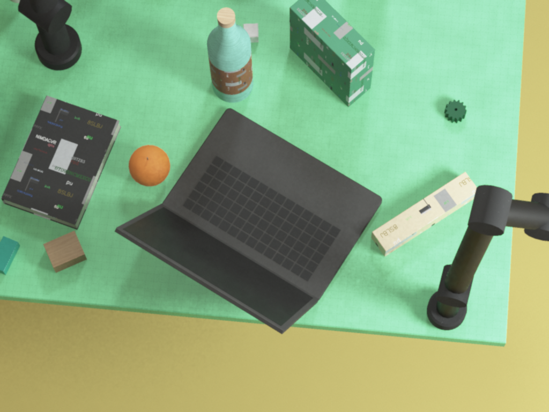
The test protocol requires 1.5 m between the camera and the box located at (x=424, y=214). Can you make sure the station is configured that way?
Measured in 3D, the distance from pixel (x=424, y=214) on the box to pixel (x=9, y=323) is 1.27 m.
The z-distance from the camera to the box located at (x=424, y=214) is 2.91 m.
